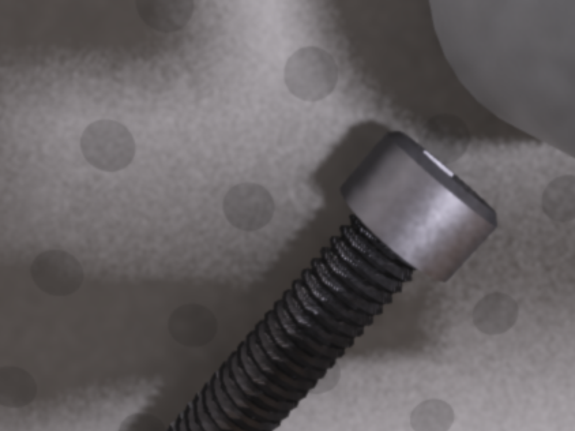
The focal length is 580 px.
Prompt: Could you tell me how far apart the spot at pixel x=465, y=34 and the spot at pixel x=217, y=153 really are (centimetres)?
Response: Approximately 6.3 cm

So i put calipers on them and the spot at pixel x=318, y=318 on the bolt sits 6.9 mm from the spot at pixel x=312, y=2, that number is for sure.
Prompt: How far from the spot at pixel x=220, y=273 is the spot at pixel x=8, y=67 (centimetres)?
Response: Approximately 6.7 cm

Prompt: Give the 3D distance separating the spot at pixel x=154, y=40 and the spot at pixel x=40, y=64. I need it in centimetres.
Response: Approximately 2.6 cm

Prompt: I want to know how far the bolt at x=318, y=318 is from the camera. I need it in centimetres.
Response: Approximately 12.3 cm

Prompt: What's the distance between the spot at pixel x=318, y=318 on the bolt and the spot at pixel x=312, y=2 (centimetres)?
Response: That 6.9 mm doesn't fit this picture. I'd estimate 6.9 cm.

